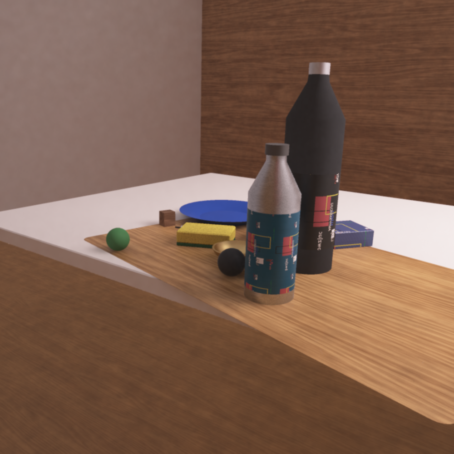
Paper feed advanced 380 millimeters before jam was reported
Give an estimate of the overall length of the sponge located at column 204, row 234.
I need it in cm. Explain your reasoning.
Distance from the camera: about 81.8 cm
Edge pixels: (176, 233), (235, 238)
Size in the image = sqrt((235 - 176)^2 + (238 - 233)^2) = 59 px
Focal length: about 450 px
True size = distance from the camera * size in the image / focal length = 81.8 * 59 / 450 = 10.7 cm
